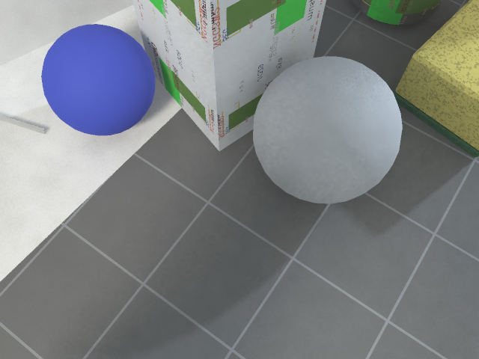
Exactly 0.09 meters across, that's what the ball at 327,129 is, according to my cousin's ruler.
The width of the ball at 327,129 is 0.09 meters.
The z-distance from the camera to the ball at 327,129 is 0.26 meters.
